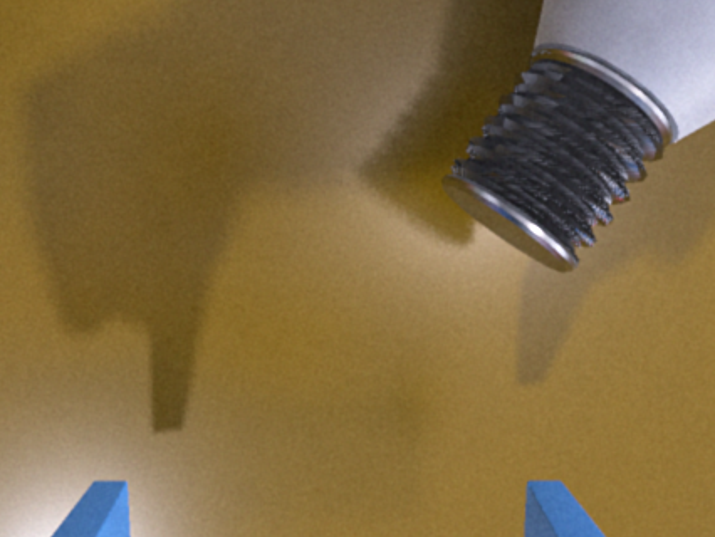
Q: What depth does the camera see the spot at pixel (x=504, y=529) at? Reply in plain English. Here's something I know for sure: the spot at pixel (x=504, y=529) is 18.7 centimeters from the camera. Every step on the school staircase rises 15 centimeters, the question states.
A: Based on your figure, 18.7 centimeters.
